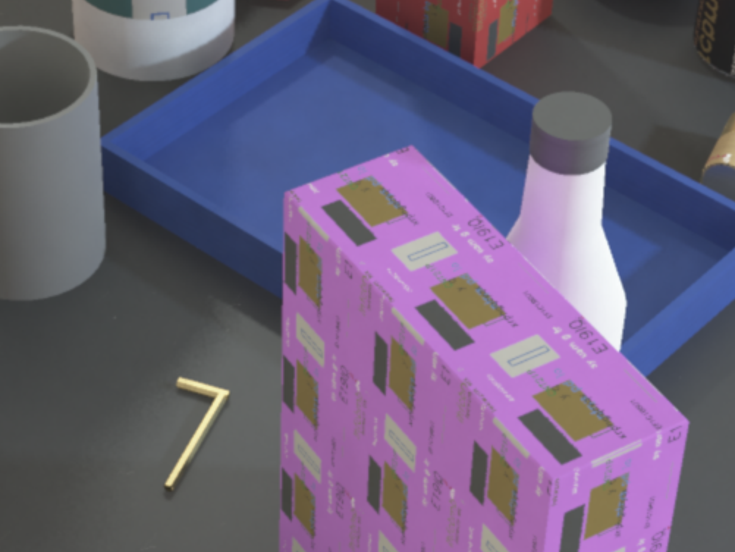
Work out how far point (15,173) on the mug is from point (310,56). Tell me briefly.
Close to 252 millimeters.
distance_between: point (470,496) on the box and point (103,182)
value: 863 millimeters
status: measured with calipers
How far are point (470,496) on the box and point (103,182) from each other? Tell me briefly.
Straight line: 863 millimeters.
